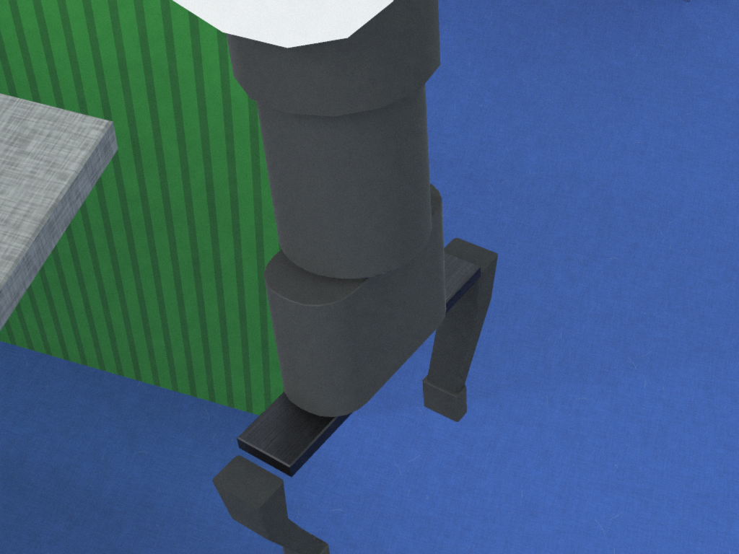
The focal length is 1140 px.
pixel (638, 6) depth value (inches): 91
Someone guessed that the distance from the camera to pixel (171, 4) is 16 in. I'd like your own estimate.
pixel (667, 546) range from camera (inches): 61
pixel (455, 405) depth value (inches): 19
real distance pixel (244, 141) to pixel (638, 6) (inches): 53
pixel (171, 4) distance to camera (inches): 44
